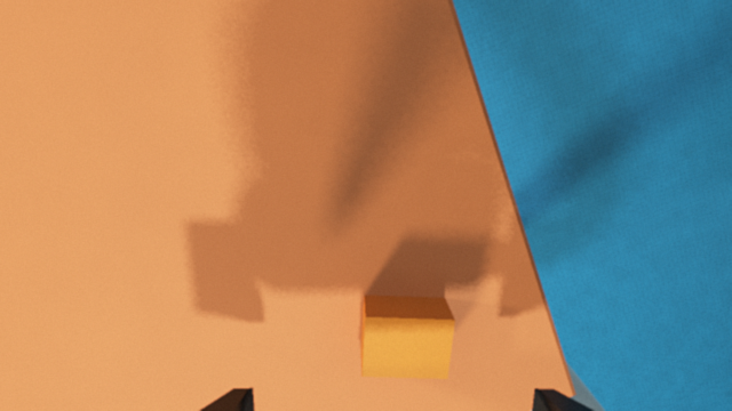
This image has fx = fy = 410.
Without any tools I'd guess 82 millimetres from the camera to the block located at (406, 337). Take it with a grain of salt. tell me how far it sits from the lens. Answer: 149 millimetres.
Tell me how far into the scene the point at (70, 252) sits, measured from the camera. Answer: 154 millimetres.
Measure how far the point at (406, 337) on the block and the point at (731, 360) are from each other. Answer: 1678 millimetres.
